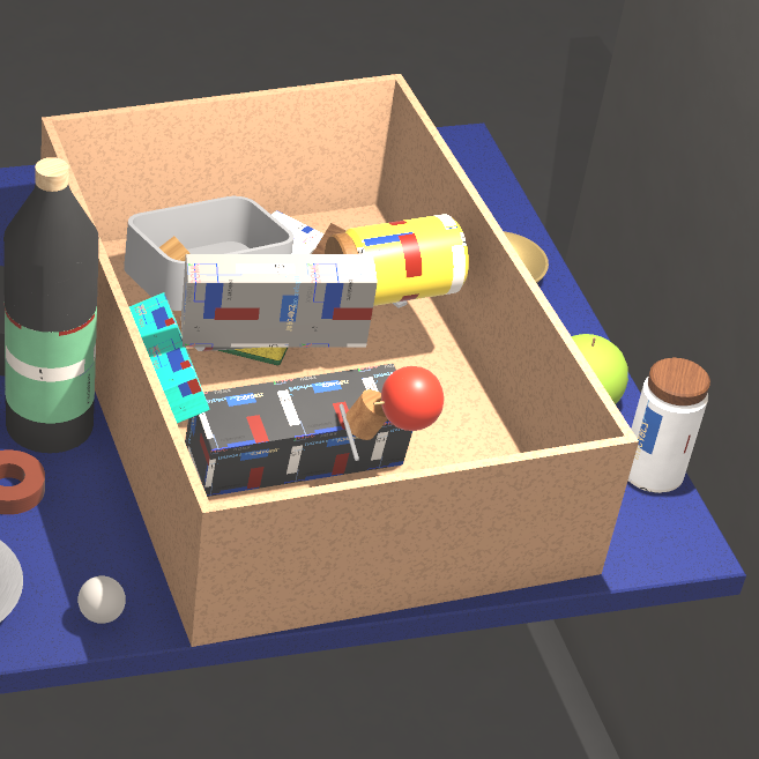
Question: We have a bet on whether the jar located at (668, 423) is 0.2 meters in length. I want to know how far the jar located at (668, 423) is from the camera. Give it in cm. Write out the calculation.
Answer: Actual span ≈ 13.6 cm
Endpoints: (645, 490), (685, 360)
Span in the image = √((685 - 645)² + (490 - 360)²) = 136 px
Focal length ≈ 2030 px
Distance from the camera = focal length × actual span / span in the image = 2030 × 13.6 / 136 = 203.0 cm
